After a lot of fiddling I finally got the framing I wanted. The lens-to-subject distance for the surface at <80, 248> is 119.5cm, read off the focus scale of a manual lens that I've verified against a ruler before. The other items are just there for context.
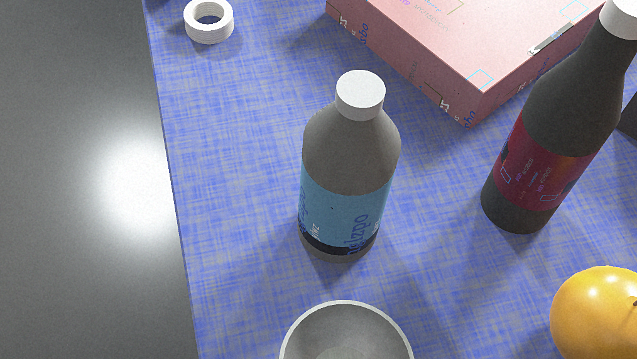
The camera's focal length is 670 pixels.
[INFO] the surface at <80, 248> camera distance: 119.5cm
